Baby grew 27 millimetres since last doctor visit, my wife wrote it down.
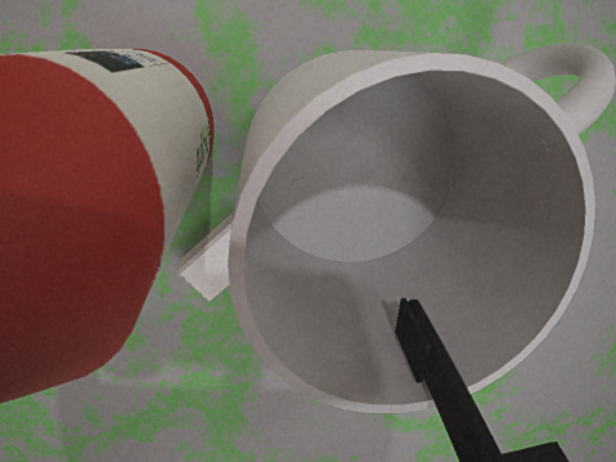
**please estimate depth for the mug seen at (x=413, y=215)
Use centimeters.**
17.1 cm

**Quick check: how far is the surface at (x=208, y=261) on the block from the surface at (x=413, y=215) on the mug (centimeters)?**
7.9 cm

